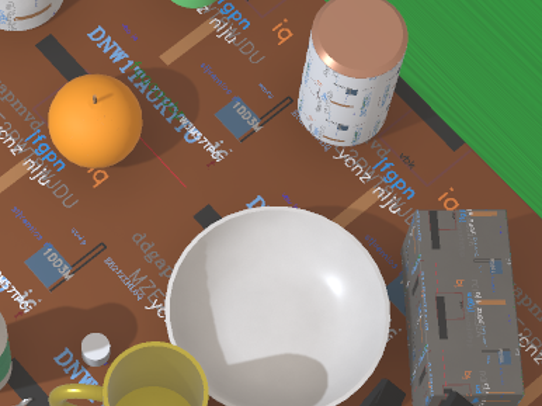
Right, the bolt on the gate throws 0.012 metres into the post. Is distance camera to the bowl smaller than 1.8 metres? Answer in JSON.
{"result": true}

